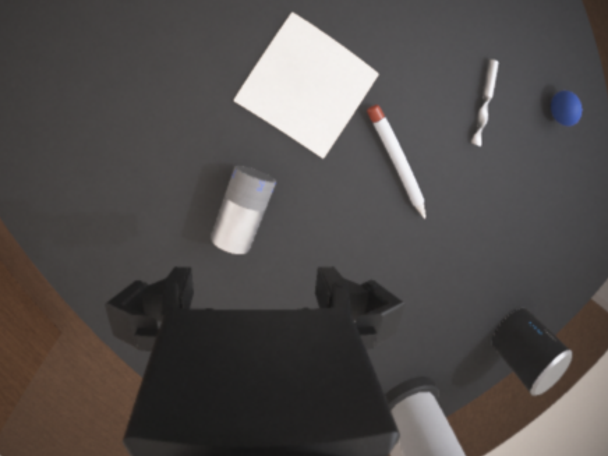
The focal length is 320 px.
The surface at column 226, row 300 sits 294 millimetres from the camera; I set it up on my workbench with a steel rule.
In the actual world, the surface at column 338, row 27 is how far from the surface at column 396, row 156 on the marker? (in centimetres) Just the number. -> 11.5
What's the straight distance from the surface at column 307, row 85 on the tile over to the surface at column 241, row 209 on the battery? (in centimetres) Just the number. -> 10.8
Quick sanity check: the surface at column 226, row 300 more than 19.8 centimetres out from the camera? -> yes
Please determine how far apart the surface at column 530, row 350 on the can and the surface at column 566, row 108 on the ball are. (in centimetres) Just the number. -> 28.4
